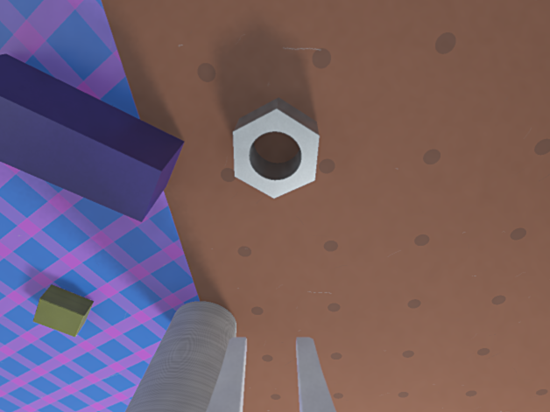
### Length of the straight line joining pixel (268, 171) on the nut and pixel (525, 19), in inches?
Approximately 5 in.

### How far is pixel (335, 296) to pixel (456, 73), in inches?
Approximately 5.9 in.

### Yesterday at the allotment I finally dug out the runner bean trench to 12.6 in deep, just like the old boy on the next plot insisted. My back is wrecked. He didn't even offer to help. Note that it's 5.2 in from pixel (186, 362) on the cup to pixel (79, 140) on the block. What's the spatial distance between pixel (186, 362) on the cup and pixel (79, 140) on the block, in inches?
5.2 in.

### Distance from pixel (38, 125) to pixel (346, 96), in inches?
Approximately 5.3 in.

